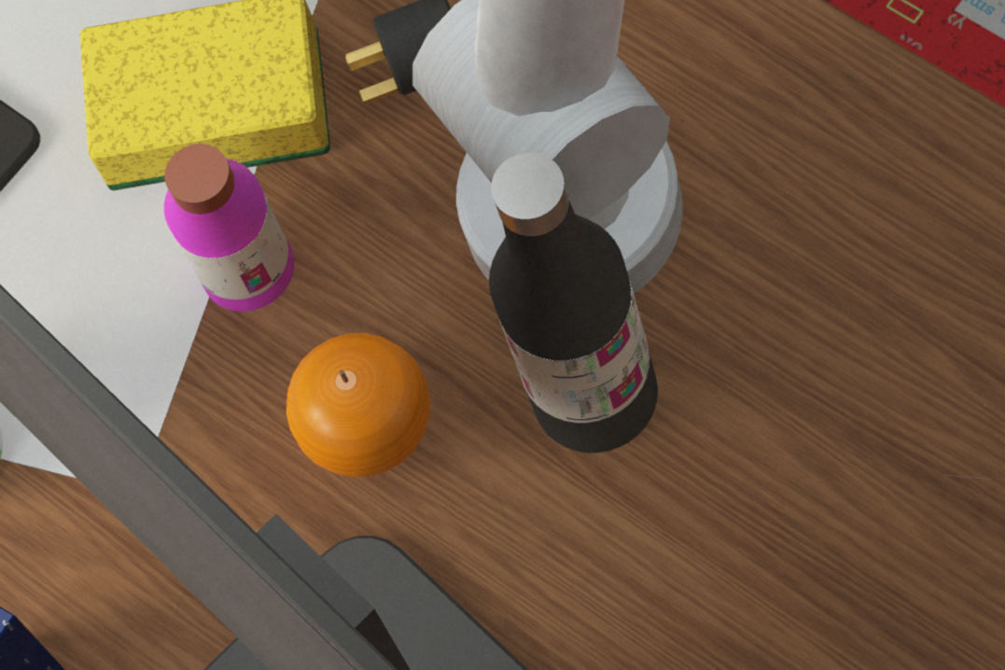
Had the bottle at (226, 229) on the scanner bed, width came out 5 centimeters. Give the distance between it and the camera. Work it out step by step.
Actual size = 5.0 cm (your figure)
Endpoints: (182, 250), (268, 202)
Size in the image = √((268 − 182)² + (250 − 202)²) = 98 px
Focal length ≈ 3230 px
Distance = focal length × actual size ÷ size in the image = 3230 × 5.0 ÷ 98 = 164.8 cm
